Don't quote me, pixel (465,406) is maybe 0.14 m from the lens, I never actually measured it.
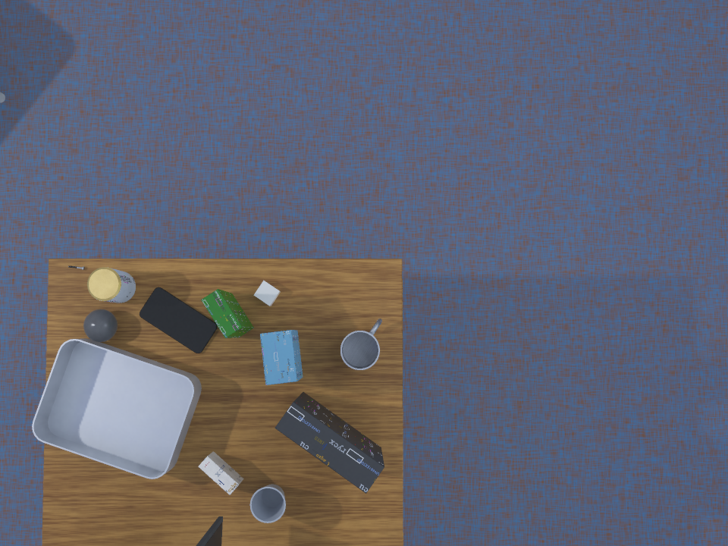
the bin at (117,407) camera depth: 1.84 m
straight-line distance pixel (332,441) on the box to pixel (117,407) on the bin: 0.53 m
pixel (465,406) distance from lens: 2.53 m
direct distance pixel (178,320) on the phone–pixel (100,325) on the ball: 0.16 m
